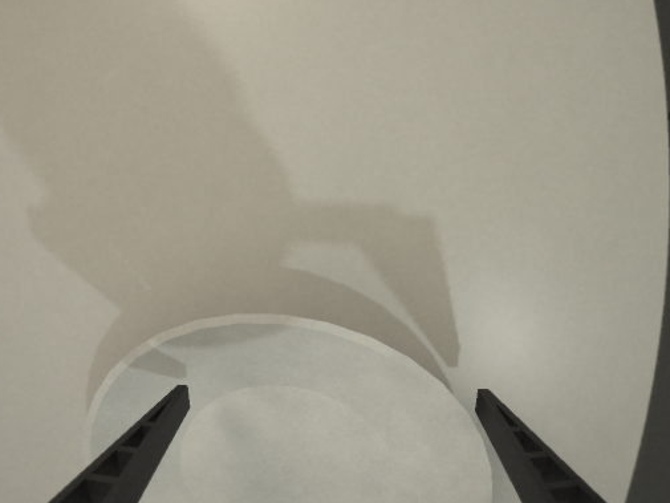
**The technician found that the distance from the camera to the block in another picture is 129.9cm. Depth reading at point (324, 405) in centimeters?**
It's about 16.5cm away.

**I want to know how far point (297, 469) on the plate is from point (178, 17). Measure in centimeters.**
Just about 17.1cm.

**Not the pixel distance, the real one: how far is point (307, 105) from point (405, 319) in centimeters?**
About 7.9cm apart.

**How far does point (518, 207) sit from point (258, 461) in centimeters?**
Looks like 13.4cm.

